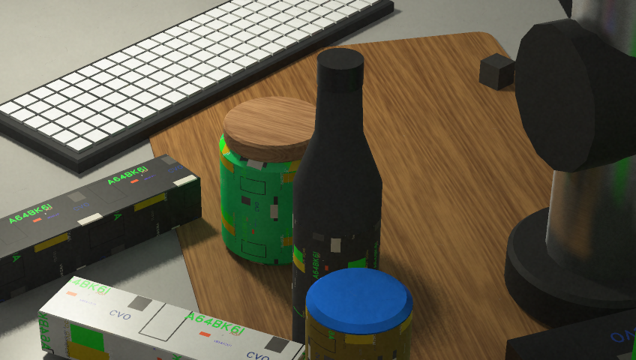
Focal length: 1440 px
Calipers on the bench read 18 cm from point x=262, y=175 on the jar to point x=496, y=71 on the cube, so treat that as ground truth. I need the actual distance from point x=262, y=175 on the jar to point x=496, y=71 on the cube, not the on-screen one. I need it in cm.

18

